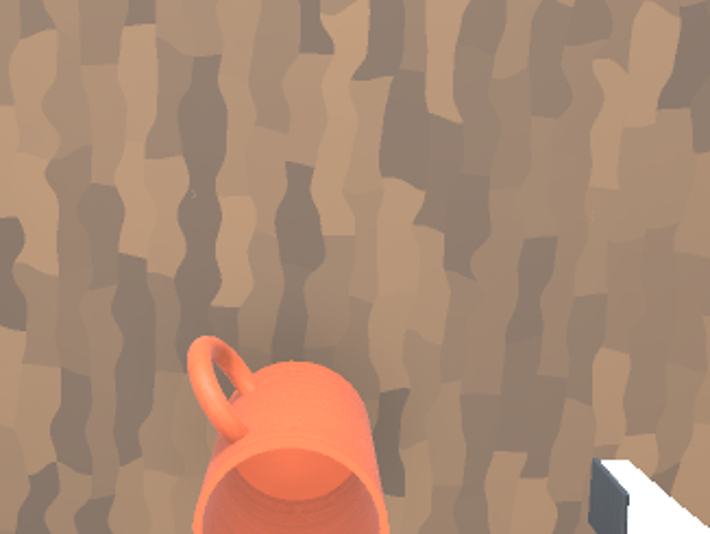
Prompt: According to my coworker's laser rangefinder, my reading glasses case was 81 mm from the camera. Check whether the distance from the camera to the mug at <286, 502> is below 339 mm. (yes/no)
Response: no

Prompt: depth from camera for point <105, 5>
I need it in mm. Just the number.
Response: 420

